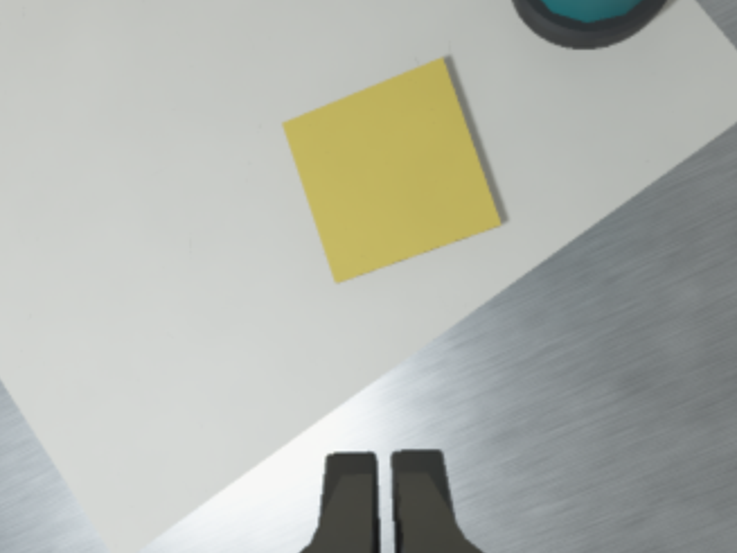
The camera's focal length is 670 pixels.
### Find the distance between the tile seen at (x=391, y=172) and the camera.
It's about 38.6 centimeters away.

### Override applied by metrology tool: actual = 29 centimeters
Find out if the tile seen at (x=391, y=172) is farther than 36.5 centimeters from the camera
No.

